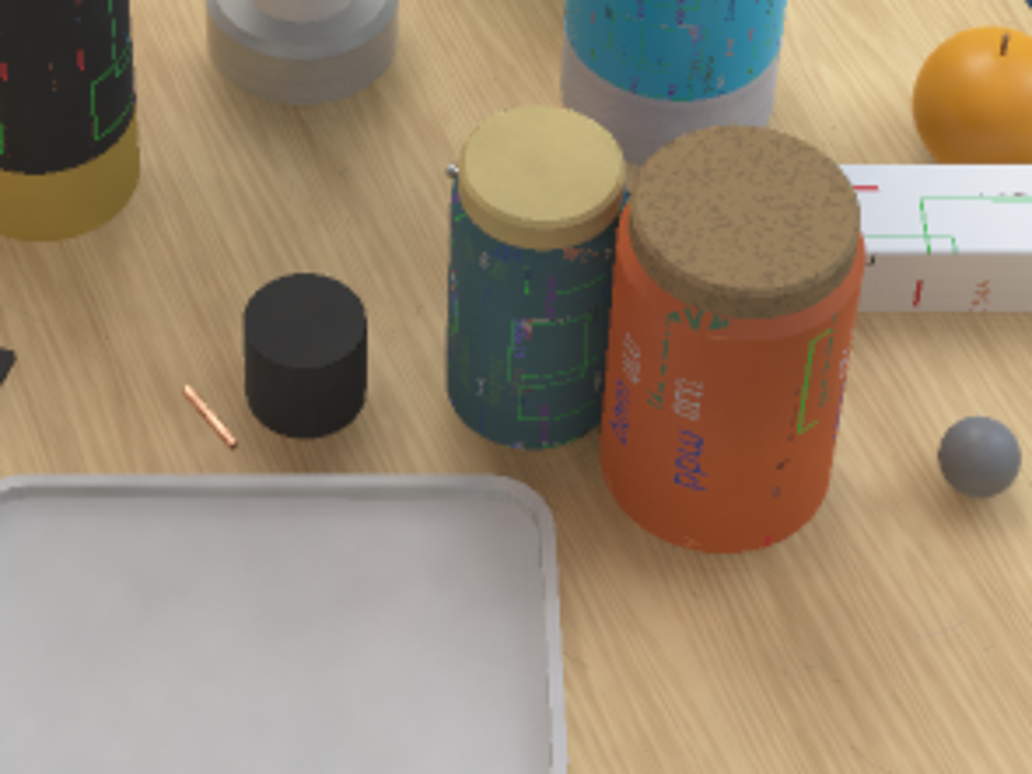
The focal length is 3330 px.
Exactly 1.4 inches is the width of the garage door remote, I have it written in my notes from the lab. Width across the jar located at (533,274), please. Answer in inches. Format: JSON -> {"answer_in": 2.2}
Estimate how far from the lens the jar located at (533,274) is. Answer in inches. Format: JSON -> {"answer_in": 46}
